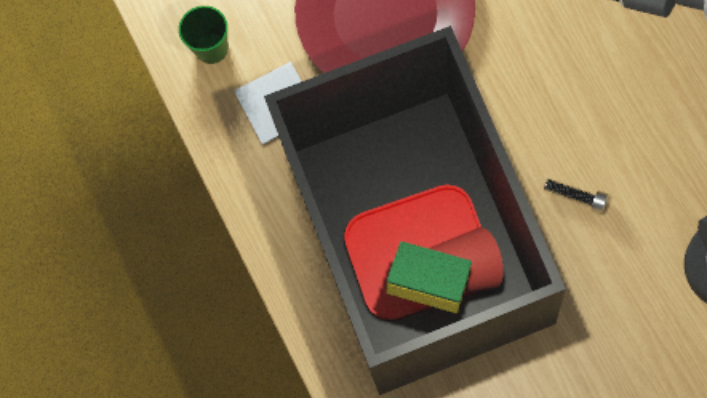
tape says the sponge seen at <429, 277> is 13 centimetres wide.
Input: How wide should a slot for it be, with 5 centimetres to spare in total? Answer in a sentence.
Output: That comes to 18 centimetres.
